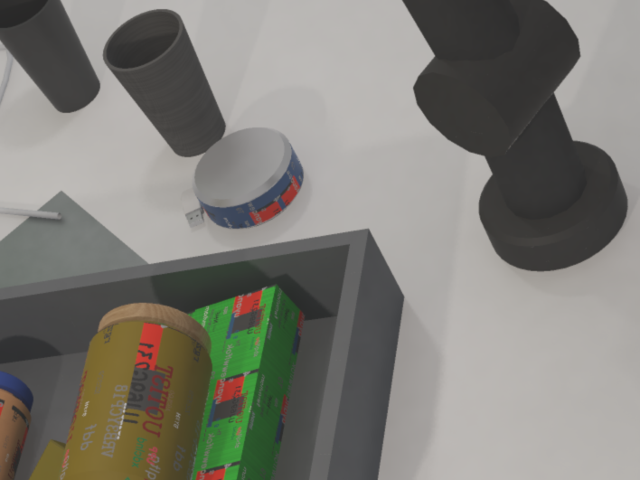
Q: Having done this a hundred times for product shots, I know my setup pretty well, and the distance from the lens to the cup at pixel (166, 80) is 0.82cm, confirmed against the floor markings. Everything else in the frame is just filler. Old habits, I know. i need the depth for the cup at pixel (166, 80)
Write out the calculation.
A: 0.82cm can't be right, so I'll go by the picture.
Physical size ≈ 6.0 cm
Opposite edges: (139, 106), (199, 60)
Apparent size = √((199 − 139)² + (106 − 60)²) = 76 px
Focal length ≈ 1880 px
Distance = focal length × physical size / apparent size = 1880 × 6.0 / 76 = 148.4 cm
